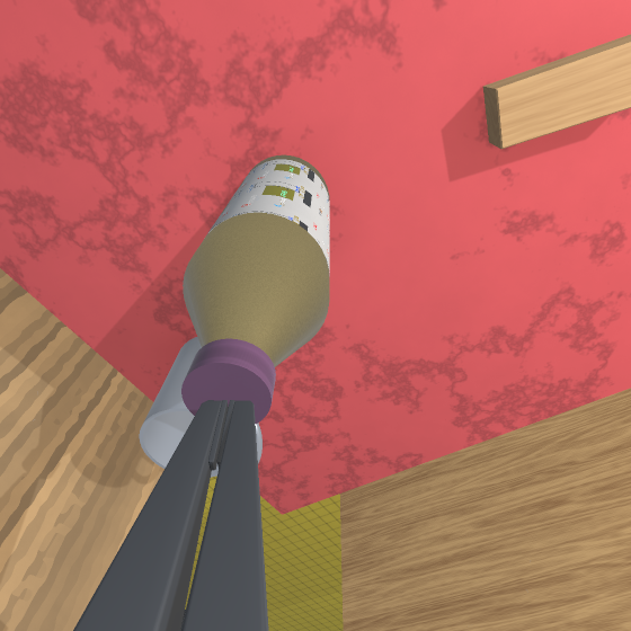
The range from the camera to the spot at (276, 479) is 0.505 metres.
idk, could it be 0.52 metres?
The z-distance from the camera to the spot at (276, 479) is 0.505 metres.
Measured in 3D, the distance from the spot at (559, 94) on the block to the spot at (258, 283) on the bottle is 0.23 metres.
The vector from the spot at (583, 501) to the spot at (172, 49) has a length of 0.639 metres.
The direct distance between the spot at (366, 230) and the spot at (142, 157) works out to 0.178 metres.
